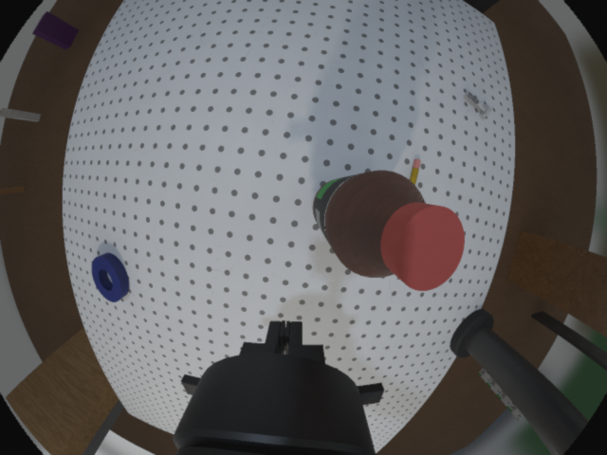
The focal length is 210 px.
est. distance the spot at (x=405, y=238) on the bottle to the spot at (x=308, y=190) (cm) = 15.3
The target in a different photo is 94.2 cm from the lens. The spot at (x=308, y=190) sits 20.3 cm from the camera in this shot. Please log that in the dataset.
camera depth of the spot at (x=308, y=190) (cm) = 20.3
